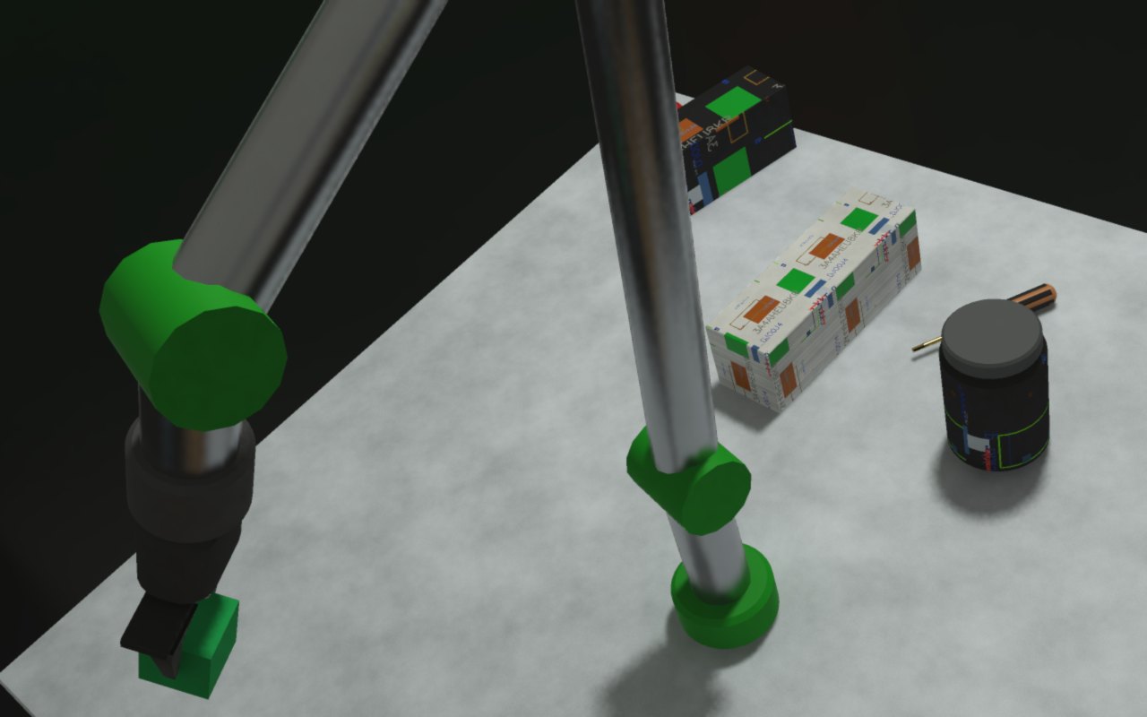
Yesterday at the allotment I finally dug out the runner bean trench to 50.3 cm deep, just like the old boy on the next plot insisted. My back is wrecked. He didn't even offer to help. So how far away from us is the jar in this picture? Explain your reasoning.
Real size: about 7.3 cm
Endpoints: (942, 388), (1048, 381)
Size in the image = sqrt((1048 - 942)^2 + (388 - 381)^2) = 106 px
Focal length: about 1390 px
Depth = focal length * real size / size in the image = 1390 * 7.3 / 106 = 95.7 cm
